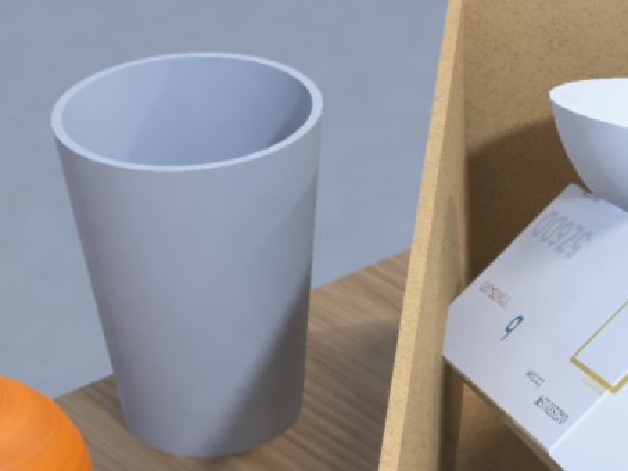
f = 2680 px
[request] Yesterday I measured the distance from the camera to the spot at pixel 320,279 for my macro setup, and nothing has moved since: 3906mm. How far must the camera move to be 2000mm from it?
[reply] 1906mm
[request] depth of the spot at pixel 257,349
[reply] 1134mm
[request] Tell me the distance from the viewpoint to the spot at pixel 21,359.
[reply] 3752mm
